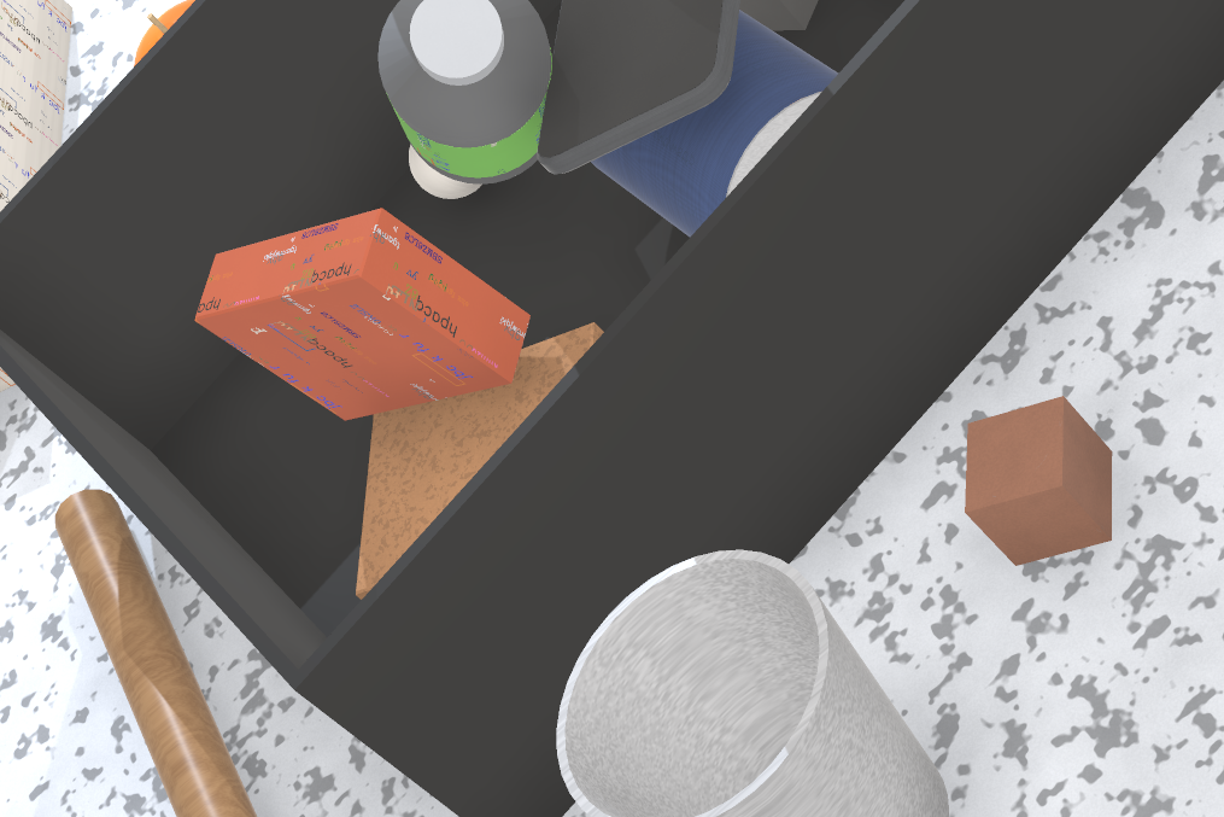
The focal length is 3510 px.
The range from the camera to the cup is 106 centimetres.
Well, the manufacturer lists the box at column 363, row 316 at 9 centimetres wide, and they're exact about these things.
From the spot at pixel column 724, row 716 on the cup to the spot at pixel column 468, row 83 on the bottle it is 23.5 centimetres.
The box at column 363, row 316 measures 9 centimetres across.
